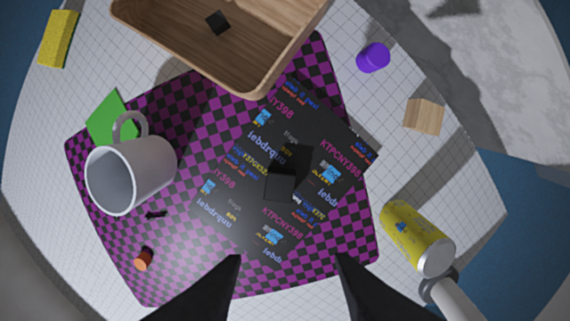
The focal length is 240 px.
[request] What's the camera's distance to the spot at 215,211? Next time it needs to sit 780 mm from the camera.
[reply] 324 mm
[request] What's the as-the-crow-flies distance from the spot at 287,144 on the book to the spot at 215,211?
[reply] 138 mm
